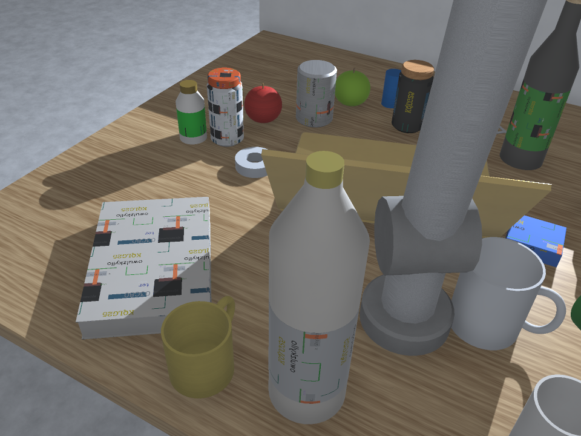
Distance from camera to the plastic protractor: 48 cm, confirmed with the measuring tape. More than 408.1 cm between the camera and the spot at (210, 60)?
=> No
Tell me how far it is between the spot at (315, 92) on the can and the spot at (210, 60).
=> 192.2 cm
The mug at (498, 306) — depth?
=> 63.1 cm
